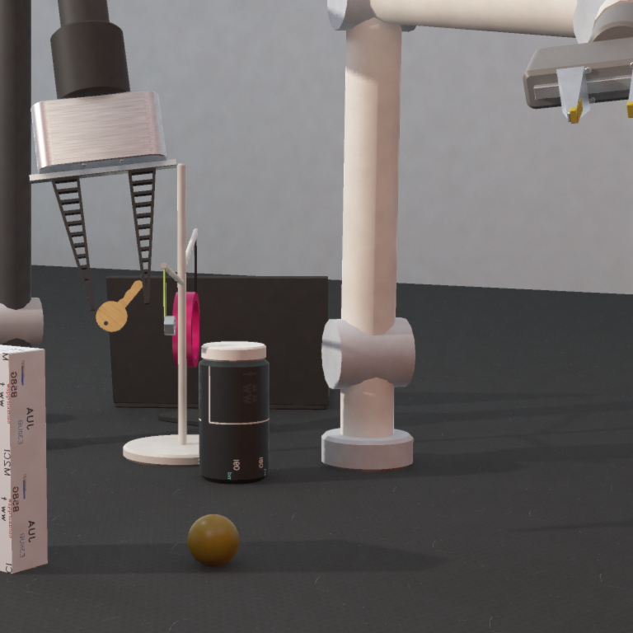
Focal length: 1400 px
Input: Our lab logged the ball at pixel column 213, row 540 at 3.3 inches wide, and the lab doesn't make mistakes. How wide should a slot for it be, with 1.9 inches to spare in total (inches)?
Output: 5.2
